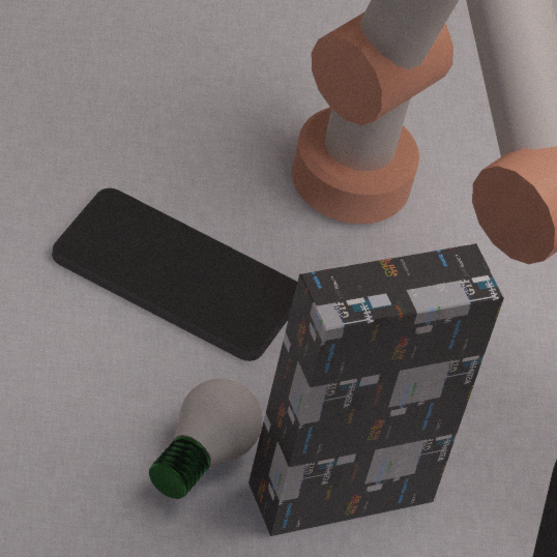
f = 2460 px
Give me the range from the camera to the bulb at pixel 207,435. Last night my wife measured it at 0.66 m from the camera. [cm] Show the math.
Distance from the camera ≈ 66.0 cm (as stated)
So the depth is 66.0 cm.
